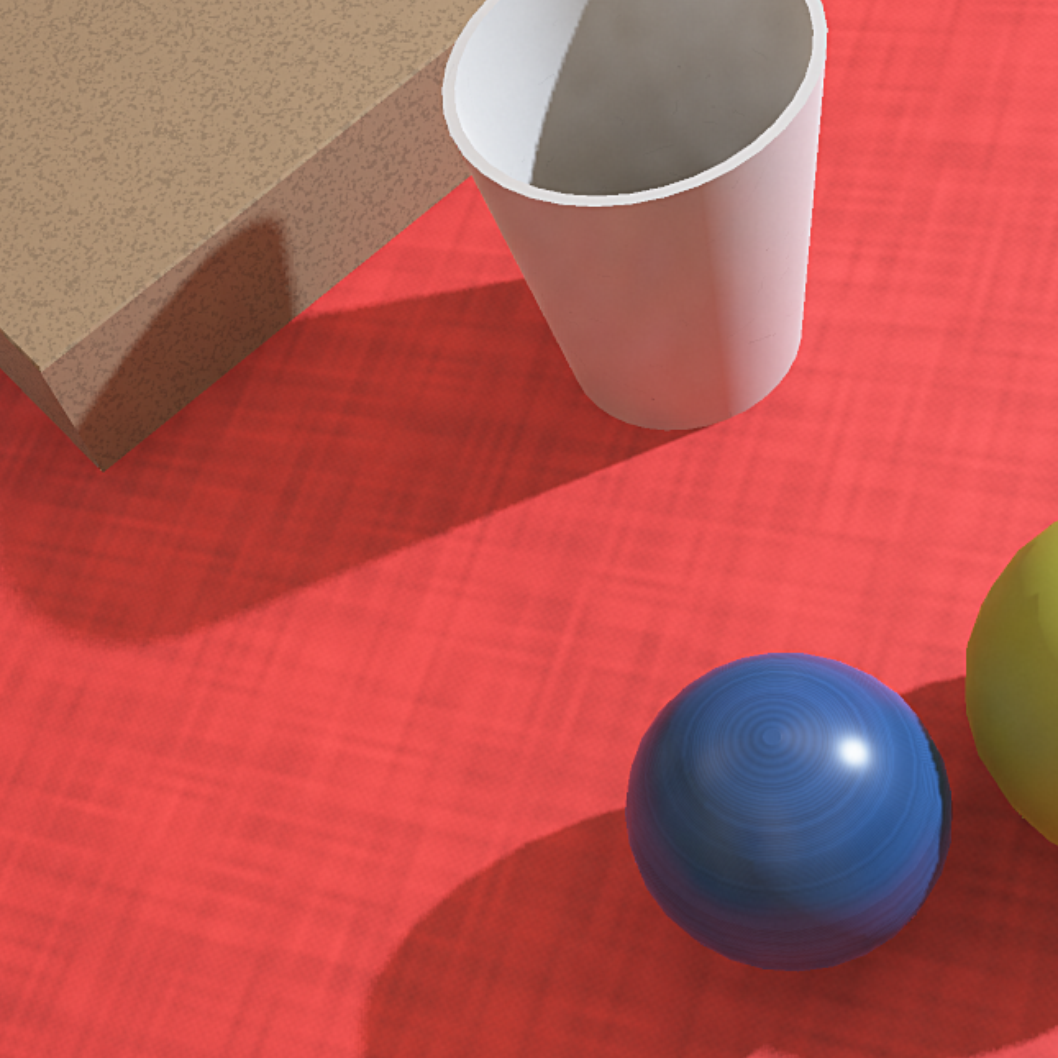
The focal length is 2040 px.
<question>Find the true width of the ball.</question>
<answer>Approx. 6.5 cm</answer>
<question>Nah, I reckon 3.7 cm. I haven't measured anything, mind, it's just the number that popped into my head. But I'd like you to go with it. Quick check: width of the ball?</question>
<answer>Approx. 6.5 cm</answer>
